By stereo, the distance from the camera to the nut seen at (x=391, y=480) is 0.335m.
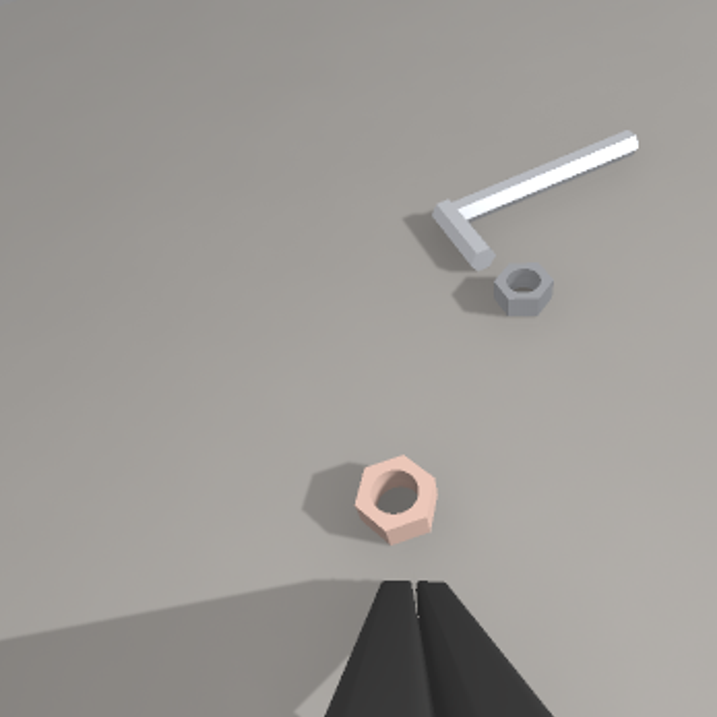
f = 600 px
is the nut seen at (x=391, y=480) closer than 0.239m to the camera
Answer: no
